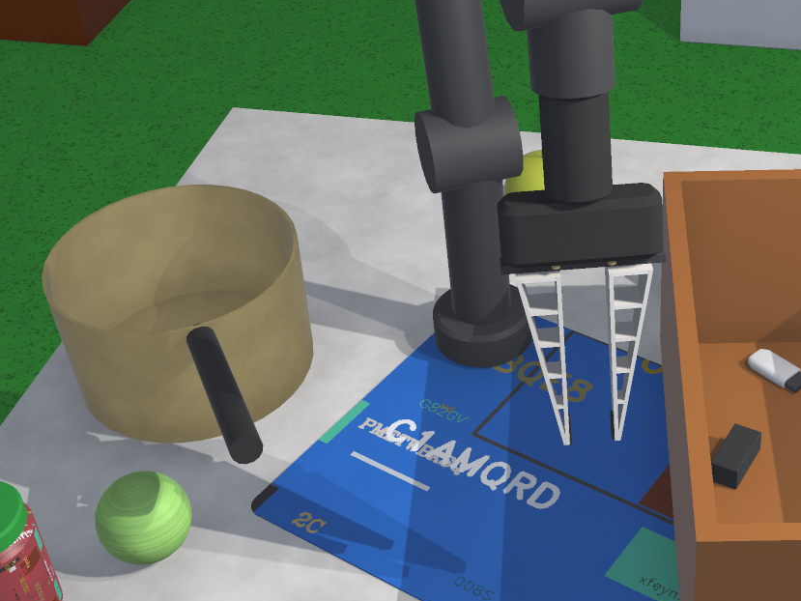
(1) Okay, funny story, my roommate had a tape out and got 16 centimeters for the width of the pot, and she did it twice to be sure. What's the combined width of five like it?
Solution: 80 centimeters
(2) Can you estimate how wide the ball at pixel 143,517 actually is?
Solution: 5.5 centimeters
